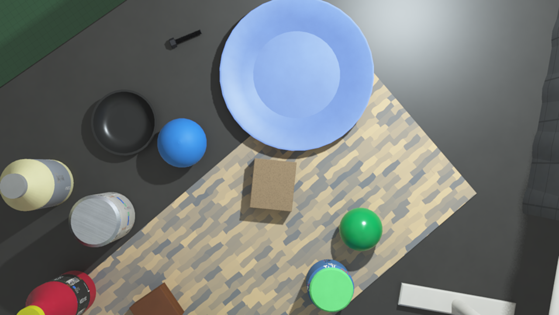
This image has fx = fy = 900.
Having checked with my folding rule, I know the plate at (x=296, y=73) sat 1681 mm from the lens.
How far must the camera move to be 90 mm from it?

1591 mm

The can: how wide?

about 85 mm

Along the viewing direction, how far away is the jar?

about 1557 mm

